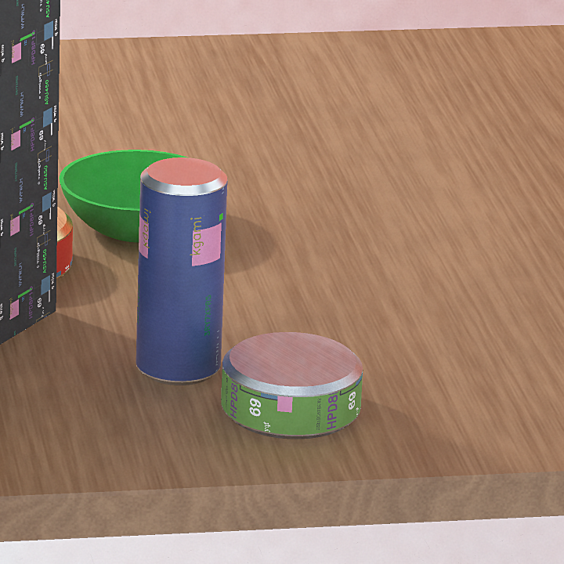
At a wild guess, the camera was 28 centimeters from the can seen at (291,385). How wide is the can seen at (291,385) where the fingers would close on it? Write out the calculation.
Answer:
Distance from the camera ≈ 204.4 cm
Edges: (222, 383), (361, 388)
Span in pixels = sqrt((361 - 222)^2 + (388 - 383)^2) = 139 px
Focal length ≈ 3390 px
Actual span = distance from the camera * span in pixels / focal length = 204.4 * 139 / 3390 = 8.4 cm
